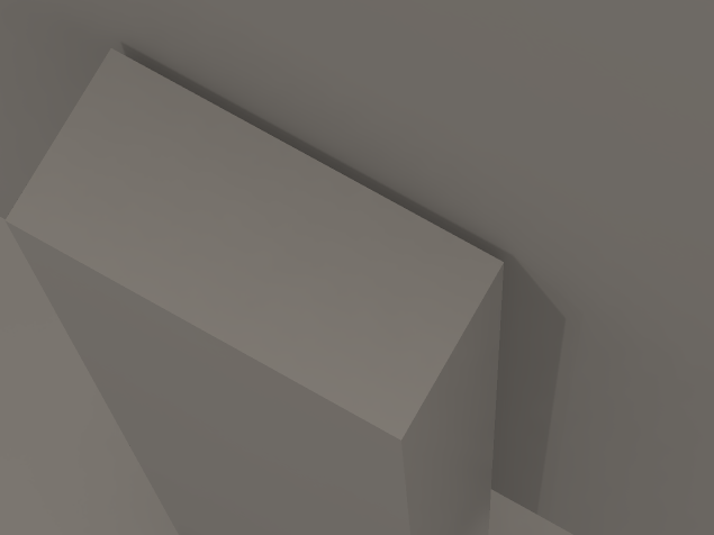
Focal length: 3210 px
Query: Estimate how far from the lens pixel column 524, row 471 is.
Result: 0.52 m.
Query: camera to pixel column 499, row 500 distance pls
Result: 0.65 m.
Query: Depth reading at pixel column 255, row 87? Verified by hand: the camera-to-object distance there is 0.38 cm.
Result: About 0.38 m, going by the photo. Is 0.38 cm a typo?
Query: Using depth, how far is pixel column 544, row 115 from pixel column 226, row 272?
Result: 0.07 m.
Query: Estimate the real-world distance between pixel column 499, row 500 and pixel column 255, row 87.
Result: 0.28 m.
